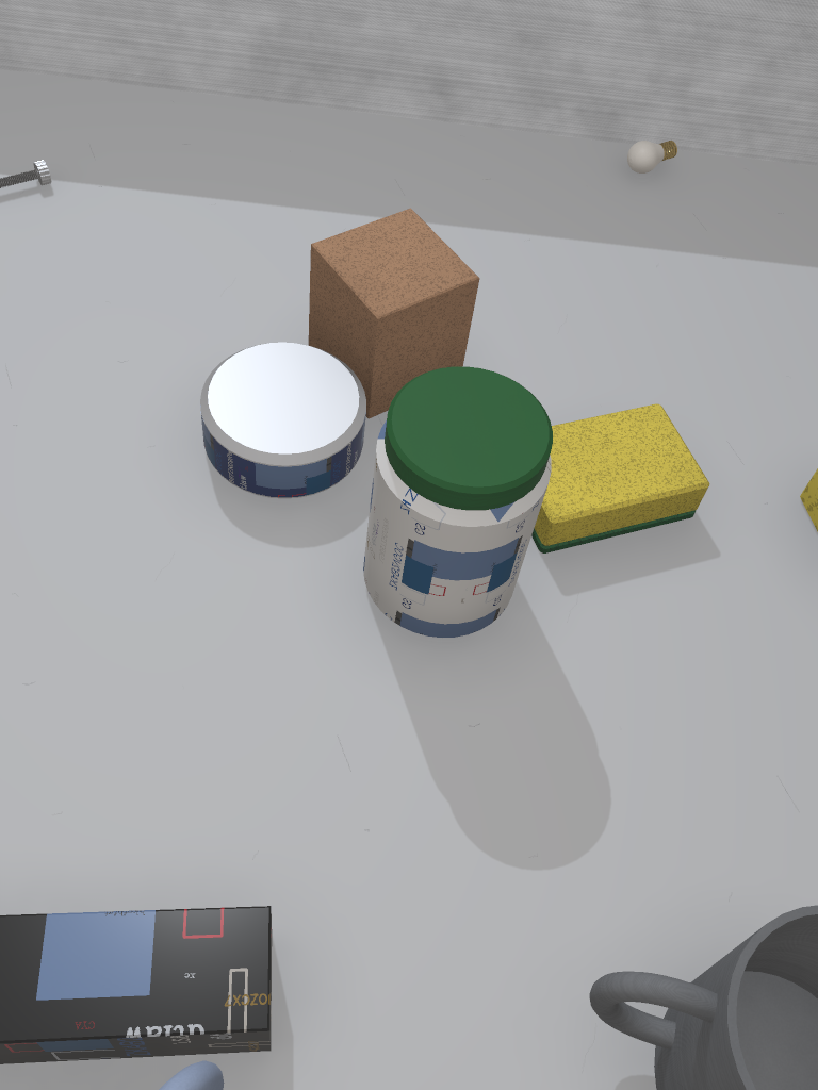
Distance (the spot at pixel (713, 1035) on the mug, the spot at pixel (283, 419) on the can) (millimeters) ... 334
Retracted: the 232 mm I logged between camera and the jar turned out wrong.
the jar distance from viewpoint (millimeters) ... 429
